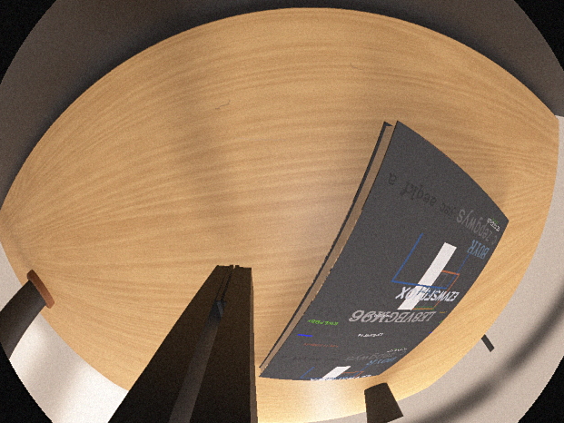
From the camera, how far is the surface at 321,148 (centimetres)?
8.5cm
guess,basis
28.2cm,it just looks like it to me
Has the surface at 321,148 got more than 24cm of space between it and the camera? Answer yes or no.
No
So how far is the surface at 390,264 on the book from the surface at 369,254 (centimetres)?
1.9cm
